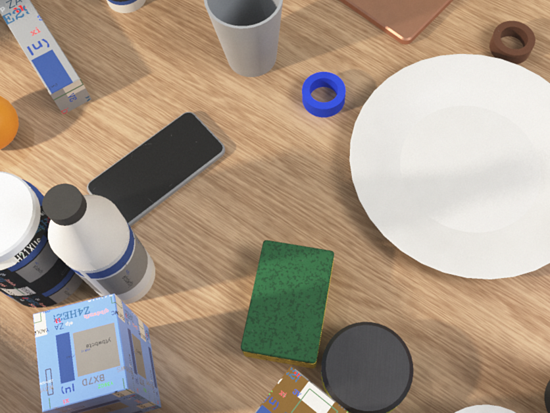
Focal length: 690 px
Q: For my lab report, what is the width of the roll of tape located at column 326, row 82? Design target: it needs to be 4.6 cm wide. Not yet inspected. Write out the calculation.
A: Distance from the camera ≈ 77.3 cm
Edge pixels: (302, 94), (345, 94)
Apparent span = 345 − 302 = 43 px
Real span = distance from the camera × apparent span / focal length = 77.3 × 43 / 690 = 4.8 cm
